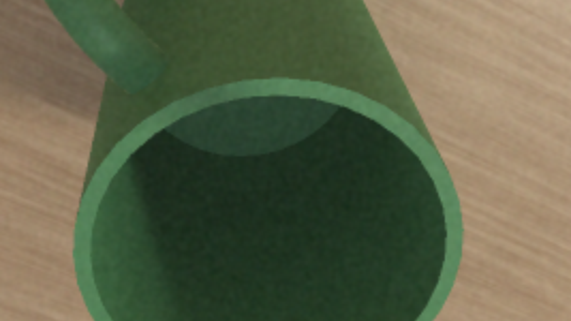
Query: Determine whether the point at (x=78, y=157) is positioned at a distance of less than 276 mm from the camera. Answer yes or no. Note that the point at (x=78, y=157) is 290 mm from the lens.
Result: No.
